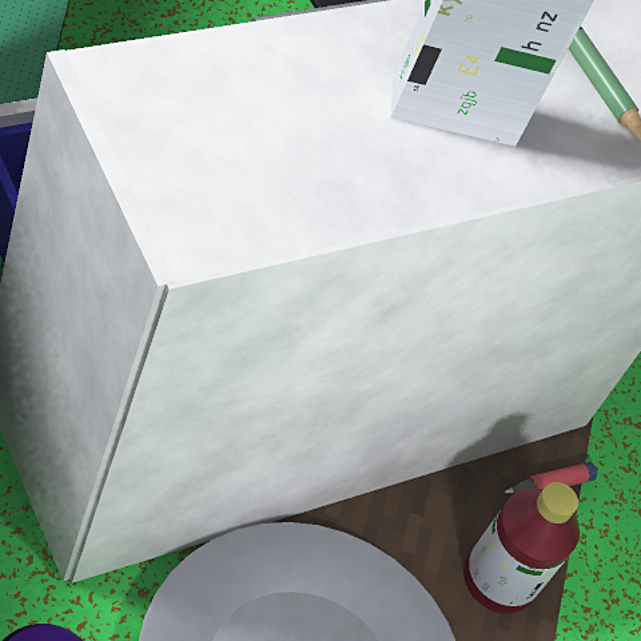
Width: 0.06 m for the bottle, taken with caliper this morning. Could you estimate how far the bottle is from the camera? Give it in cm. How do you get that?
True size = 6.0 cm, as given
Edges: (493, 521), (557, 569)
Size in pixels = √((557 - 493)² + (569 - 521)²) = 80 px
Focal length ≈ 1760 px
Distance from the camera = focal length × true size / size in pixels = 1760 × 6.0 / 80 = 132.0 cm
